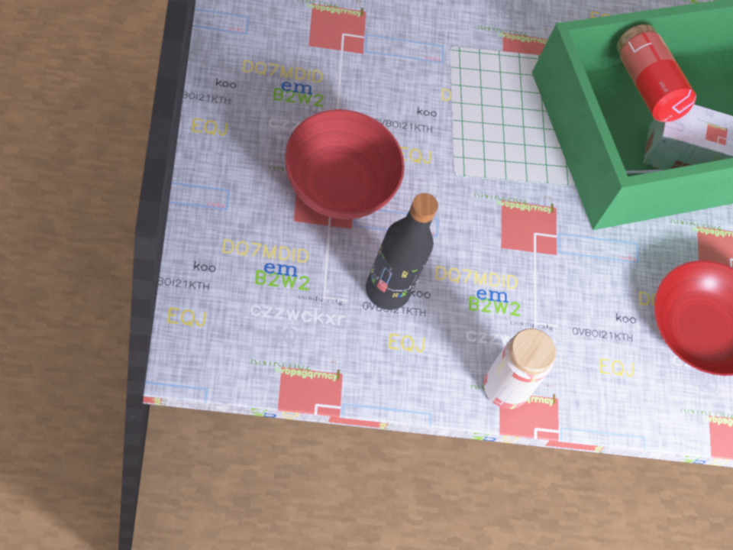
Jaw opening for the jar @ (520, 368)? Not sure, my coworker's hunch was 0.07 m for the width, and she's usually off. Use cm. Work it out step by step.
Distance from the camera ≈ 166.4 cm
Edge pixels: (500, 353), (539, 383)
Size in the image = √((539 − 500)² + (383 − 353)²) = 49 px
Focal length ≈ 1390 px
Actual size = distance from the camera × size in the image ÷ focal length = 166.4 × 49 ÷ 1390 = 5.9 cm
